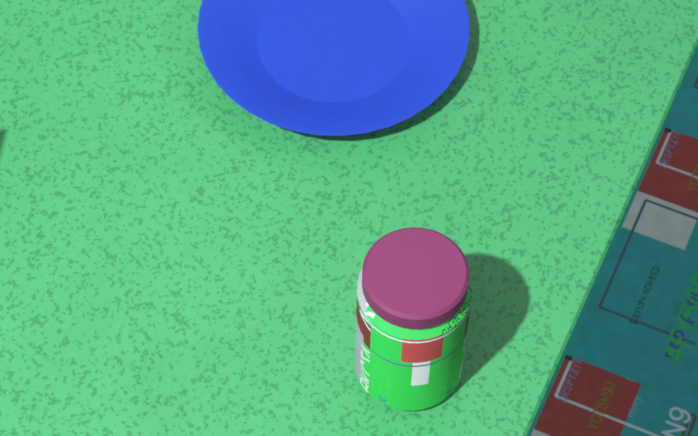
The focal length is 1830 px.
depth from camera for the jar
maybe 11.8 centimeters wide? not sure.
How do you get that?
Actual size ≈ 6.3 cm
Edge pixels: (356, 317), (468, 320)
Apparent size = √((468 - 356)² + (320 - 317)²) = 112 px
Depth = focal length · actual size / apparent size = 1830 · 6.3 / 112 = 102.9 cm
